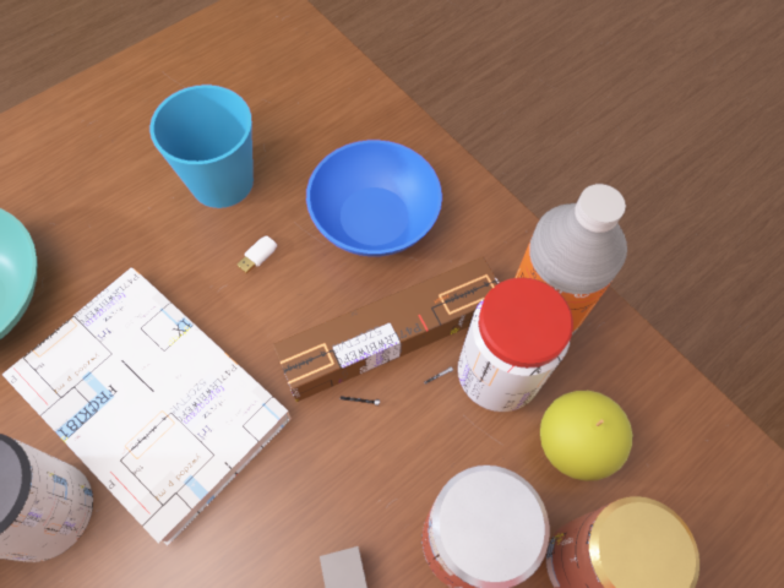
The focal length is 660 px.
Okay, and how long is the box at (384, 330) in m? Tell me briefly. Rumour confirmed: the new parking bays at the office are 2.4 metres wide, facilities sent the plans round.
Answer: About 0.196 metres, I think.
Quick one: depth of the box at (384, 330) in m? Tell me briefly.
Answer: The camera is 0.544 metres from the box at (384, 330).
